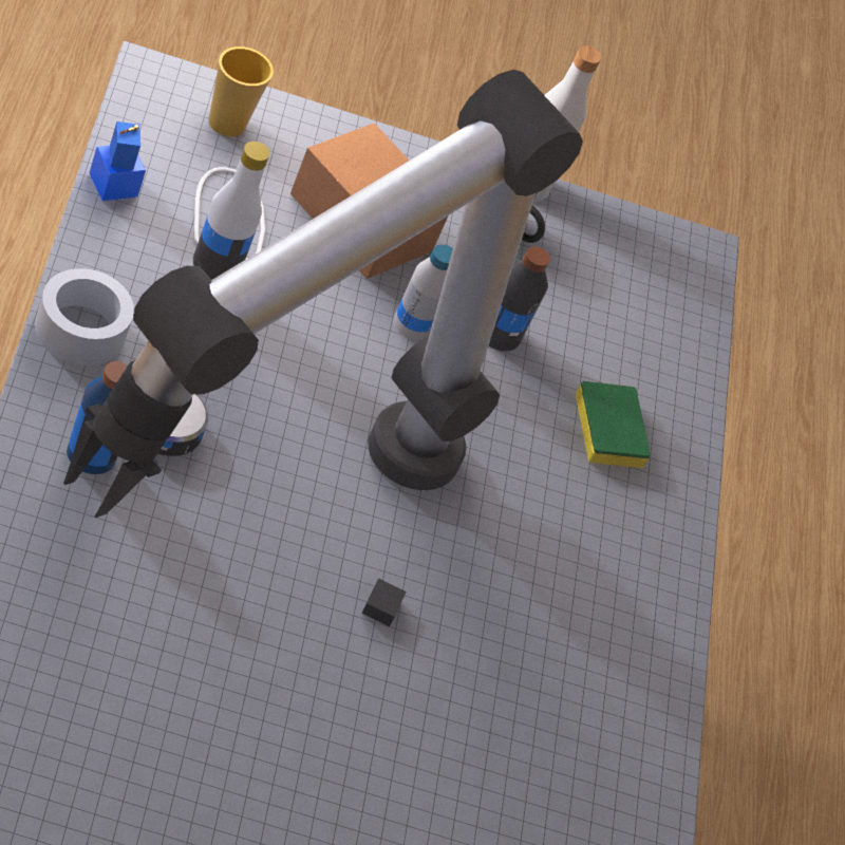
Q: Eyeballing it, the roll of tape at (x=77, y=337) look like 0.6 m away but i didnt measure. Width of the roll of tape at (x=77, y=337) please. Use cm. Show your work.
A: Depth ≈ 279.9 cm
Edge pixels: (40, 302), (127, 331)
Apparent size = √((127 - 40)² + (331 - 302)²) = 92 px
Focal length ≈ 2450 px
Real size = depth · apparent size / focal length = 279.9 · 92 / 2450 = 10.5 cm
